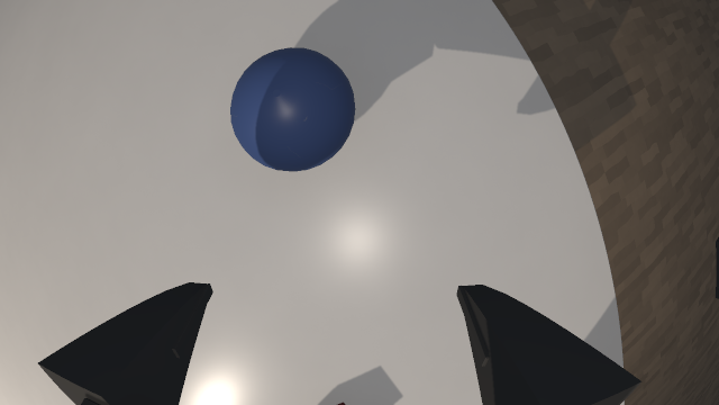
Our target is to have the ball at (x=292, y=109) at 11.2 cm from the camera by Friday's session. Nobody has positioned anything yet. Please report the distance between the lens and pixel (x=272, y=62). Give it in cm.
10.8 cm

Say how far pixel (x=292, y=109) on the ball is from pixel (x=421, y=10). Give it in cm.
11.2 cm

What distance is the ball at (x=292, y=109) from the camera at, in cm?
10.7 cm

